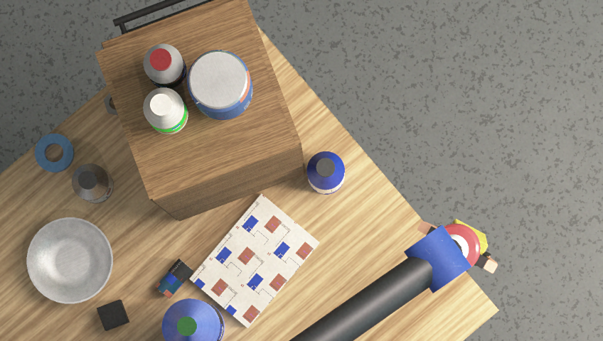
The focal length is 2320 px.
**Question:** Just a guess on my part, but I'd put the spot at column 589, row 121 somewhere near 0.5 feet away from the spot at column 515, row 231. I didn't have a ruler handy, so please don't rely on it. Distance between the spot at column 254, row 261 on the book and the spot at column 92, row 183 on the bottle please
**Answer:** about 1 foot

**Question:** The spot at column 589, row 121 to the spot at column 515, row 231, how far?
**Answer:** about 0.9 feet

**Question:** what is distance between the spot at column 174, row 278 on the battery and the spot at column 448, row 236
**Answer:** about 2.2 feet

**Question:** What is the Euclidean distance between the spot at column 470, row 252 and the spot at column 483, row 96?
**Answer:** about 3.7 feet

